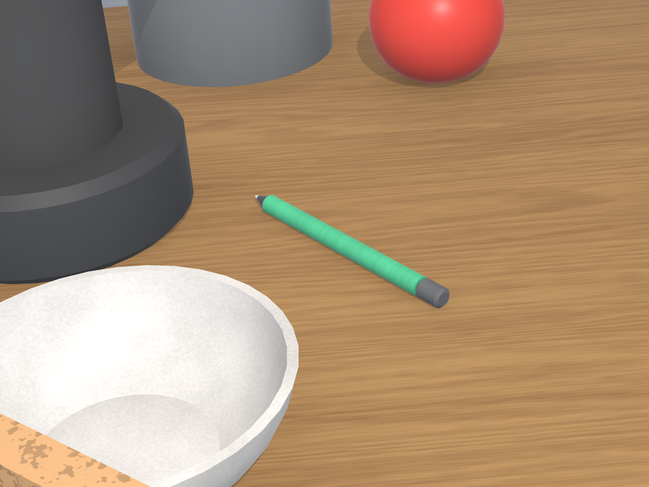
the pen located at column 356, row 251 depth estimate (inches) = 14.6
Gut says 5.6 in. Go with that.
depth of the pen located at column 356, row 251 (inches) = 14.6
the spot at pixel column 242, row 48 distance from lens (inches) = 20.1
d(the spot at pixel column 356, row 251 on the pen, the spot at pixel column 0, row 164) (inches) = 5
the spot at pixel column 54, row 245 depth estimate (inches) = 14.5
